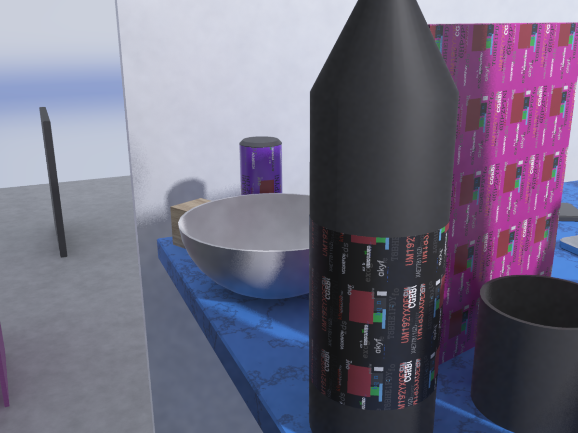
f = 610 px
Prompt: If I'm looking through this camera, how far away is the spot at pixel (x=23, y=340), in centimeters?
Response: I'd estimate 233.8 cm.

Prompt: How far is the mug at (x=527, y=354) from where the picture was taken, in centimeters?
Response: Estimated at 40.2 cm.

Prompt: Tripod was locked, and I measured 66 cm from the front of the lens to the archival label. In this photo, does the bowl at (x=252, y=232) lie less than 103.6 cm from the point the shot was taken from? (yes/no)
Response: Yes.

